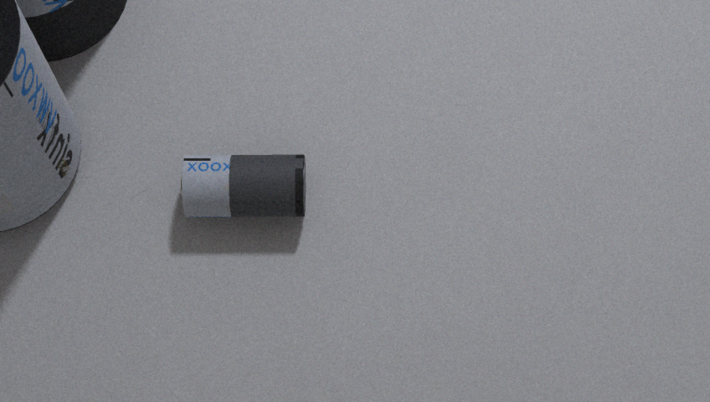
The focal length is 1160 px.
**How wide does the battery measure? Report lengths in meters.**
0.025m.

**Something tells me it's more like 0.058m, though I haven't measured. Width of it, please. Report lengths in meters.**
0.025m.

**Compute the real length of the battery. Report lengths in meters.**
0.05m.

